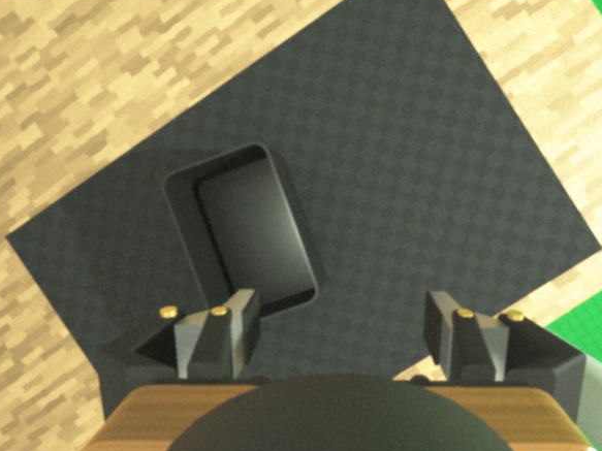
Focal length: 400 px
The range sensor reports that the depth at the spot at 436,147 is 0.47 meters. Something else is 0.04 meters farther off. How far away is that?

0.51 meters

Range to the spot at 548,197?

0.45 meters

